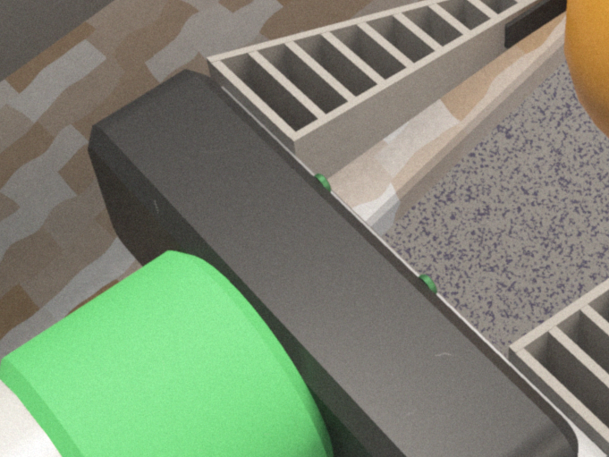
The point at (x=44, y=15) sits 43.3 cm from the camera.
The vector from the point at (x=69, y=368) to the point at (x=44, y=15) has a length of 18.4 cm.
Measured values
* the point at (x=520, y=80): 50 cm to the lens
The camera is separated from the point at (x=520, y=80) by 50 cm.
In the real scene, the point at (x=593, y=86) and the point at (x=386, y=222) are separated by 14.6 cm, point to point.
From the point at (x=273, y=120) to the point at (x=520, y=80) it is 15.9 cm.
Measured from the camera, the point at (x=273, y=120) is 36.4 cm away.
